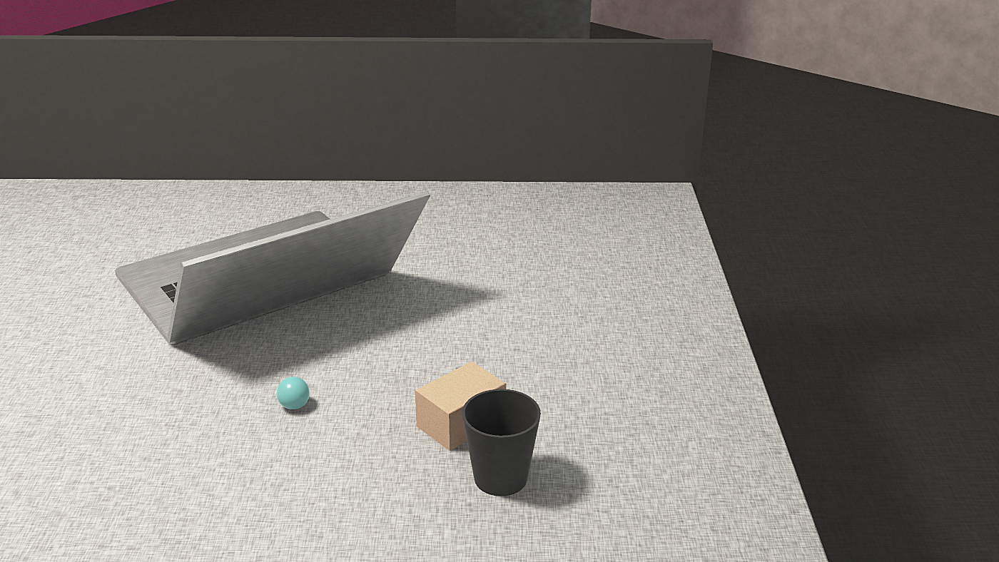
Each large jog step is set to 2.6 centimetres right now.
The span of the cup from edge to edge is 7 centimetres.
